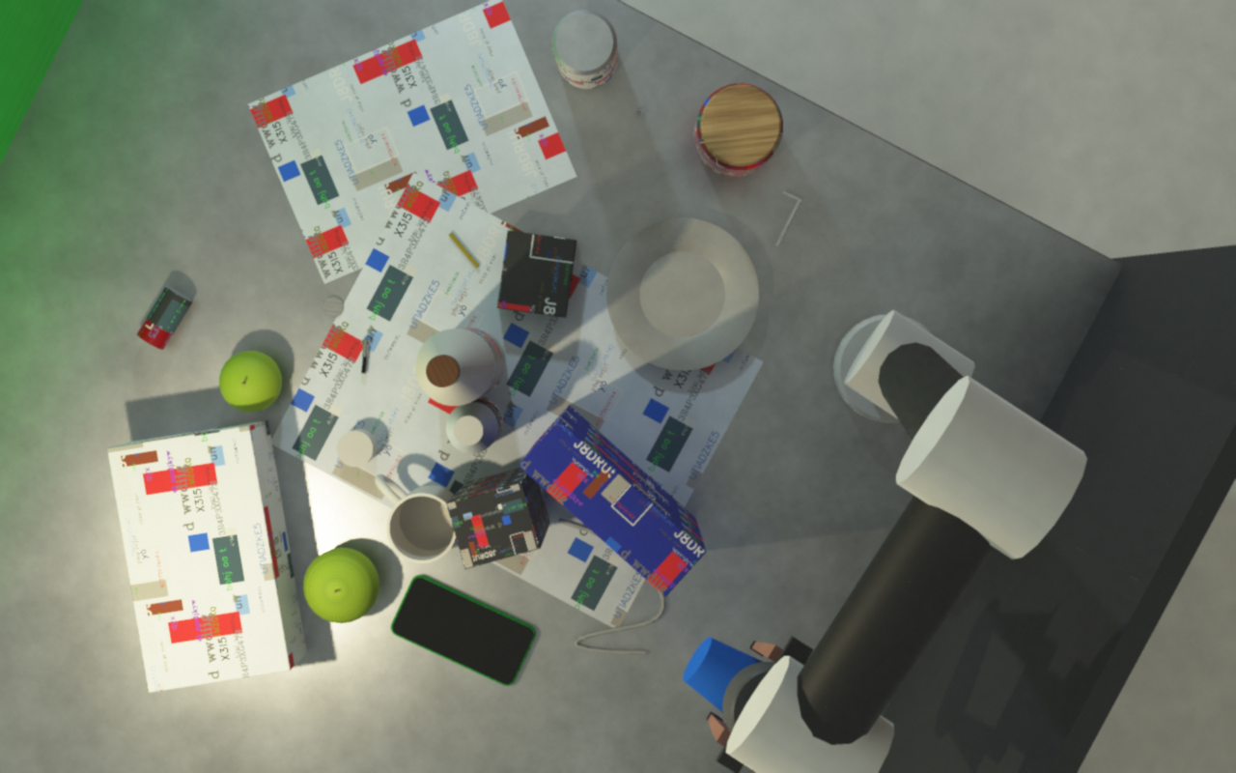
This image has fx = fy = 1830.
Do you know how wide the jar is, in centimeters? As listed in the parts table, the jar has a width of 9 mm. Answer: 9 mm can't be right. It looks like about 9 cm.
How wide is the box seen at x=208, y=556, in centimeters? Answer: roughly 17 cm
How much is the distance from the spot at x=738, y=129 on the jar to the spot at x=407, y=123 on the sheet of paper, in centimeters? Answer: 37 cm
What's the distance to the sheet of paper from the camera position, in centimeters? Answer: Estimated at 198 cm.
